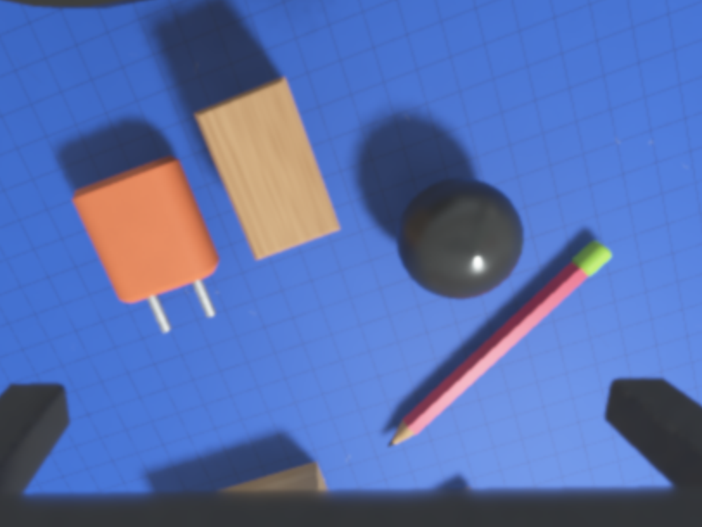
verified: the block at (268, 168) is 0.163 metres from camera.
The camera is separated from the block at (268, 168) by 0.163 metres.
